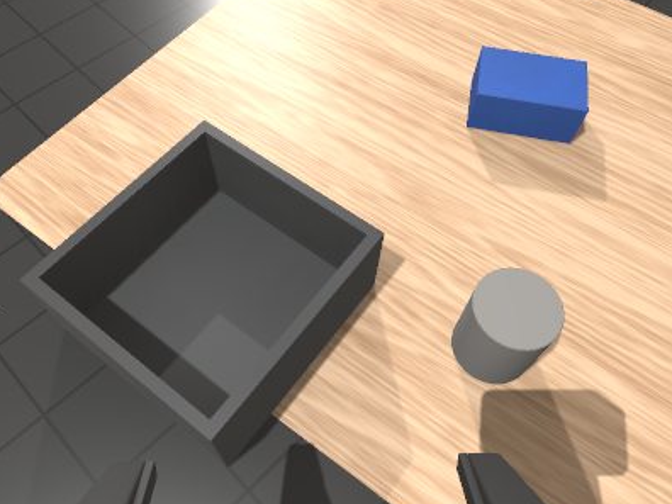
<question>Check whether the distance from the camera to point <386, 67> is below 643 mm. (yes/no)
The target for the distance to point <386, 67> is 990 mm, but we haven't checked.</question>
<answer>yes</answer>
